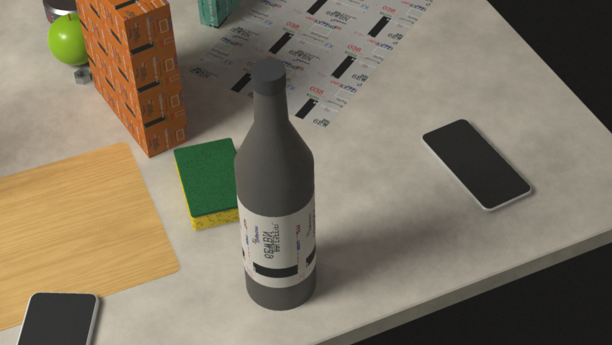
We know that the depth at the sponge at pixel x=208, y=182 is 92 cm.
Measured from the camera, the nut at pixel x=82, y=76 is 104.3 cm away.
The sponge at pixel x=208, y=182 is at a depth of 92 cm.
